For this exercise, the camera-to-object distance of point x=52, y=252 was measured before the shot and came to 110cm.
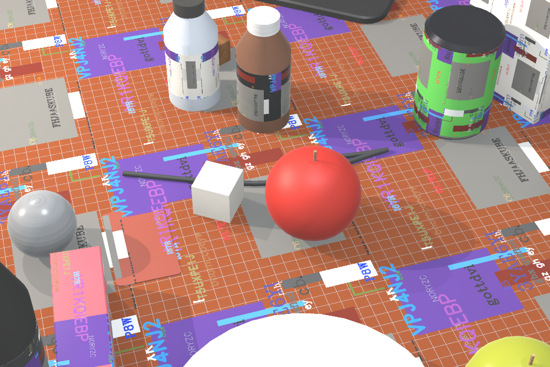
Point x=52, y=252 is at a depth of 110cm.
